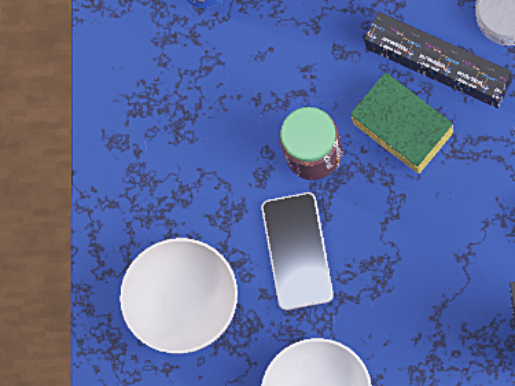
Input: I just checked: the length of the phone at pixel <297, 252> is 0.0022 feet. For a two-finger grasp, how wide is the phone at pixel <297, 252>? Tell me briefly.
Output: I'd put it at 0.2 feet.
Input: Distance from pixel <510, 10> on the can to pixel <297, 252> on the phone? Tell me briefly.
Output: About 1.3 feet apart.
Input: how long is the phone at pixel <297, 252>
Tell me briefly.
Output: I think there's been a mix-up: it looks like 0.5 feet, not 0.0022 feet.
